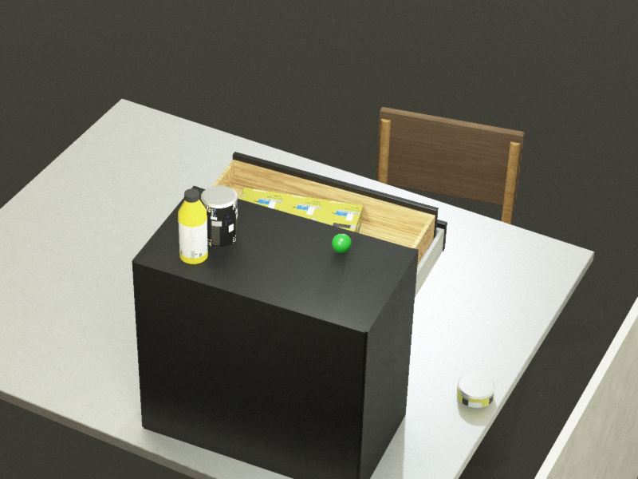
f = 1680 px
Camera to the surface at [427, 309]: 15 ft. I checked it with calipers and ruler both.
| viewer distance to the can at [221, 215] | 12.6 ft |
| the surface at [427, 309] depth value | 15 ft |
